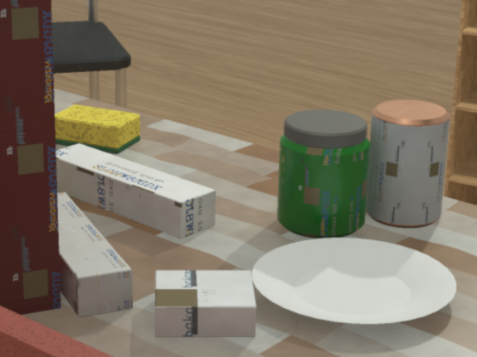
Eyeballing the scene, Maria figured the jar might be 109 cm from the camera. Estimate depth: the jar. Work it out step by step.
Real span ≈ 12.7 cm
Edge pixels: (320, 238), (326, 109)
Span in the image = √((326 − 320)² + (238 − 109)²) = 129 px
Focal length ≈ 1230 px
Distance = focal length × real span / span in the image = 1230 × 12.7 / 129 = 121.1 cm
